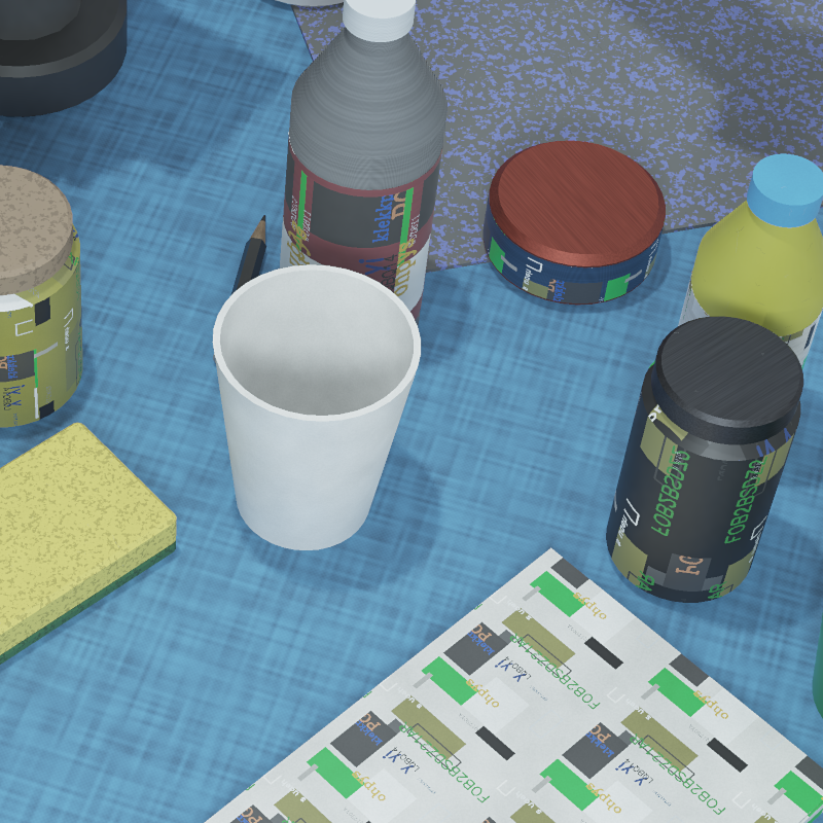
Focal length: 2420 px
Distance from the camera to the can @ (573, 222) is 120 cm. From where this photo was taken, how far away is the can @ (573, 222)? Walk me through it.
Depth = 120.0 cm (your figure)
No estimate is needed, so the answer is 120.0 cm.
